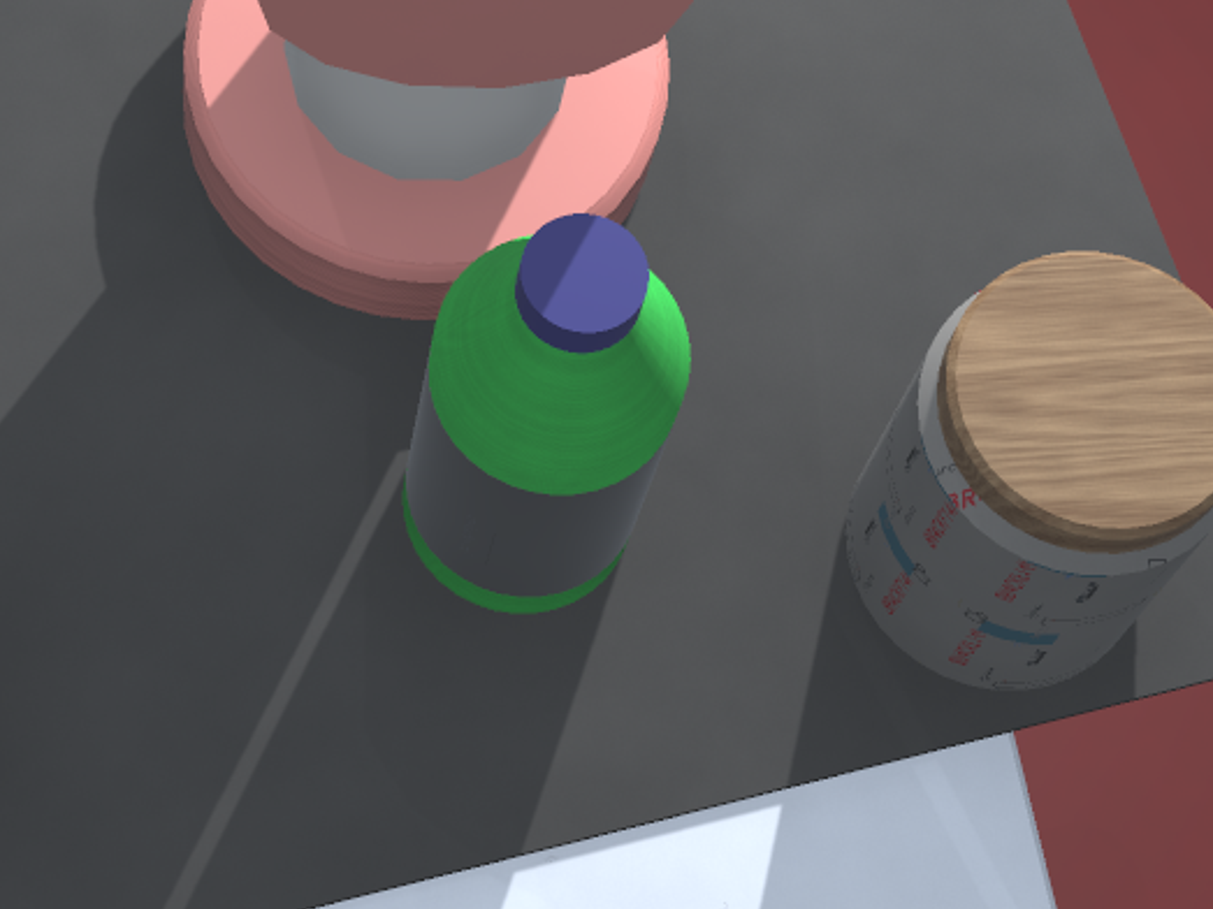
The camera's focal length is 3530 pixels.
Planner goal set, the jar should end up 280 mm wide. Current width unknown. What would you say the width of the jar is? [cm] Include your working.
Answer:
Distance from the camera ≈ 86.0 cm
Edge pixels: (922, 364), (1173, 577)
Size in the image = √((1173 - 922)² + (577 - 364)²) = 329 px
True size = distance from the camera · size in the image / focal length = 86.0 · 329 / 3530 = 8.0 cm
